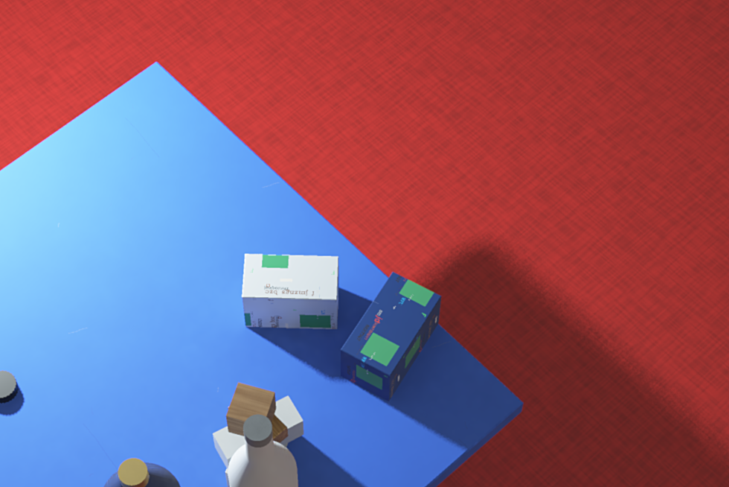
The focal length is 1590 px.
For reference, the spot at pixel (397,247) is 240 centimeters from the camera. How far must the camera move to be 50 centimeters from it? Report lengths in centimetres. 190 centimeters
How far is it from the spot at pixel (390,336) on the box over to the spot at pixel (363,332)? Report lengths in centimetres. 3 centimeters
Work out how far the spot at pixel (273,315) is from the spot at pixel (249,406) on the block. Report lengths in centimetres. 19 centimeters
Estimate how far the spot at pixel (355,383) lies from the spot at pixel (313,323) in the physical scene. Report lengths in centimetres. 8 centimeters
